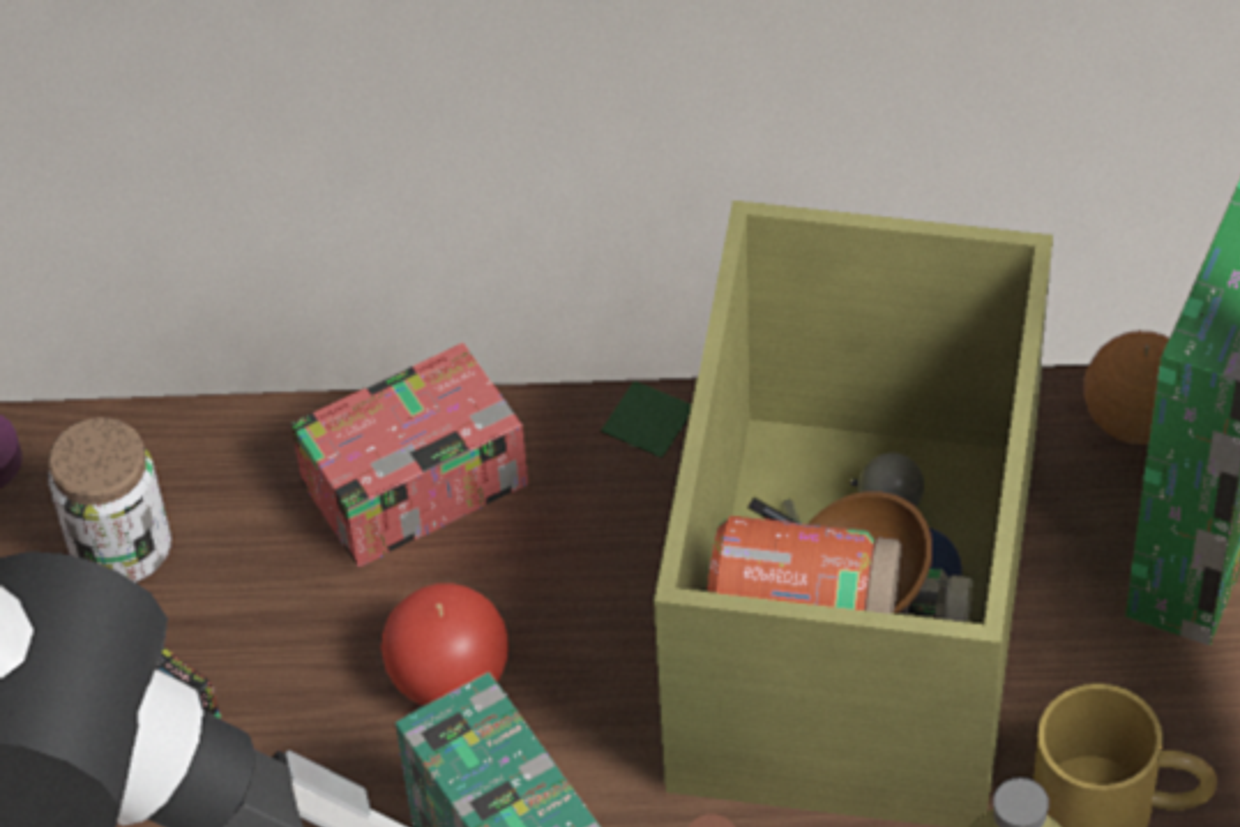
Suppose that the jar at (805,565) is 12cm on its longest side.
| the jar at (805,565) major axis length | 12cm |
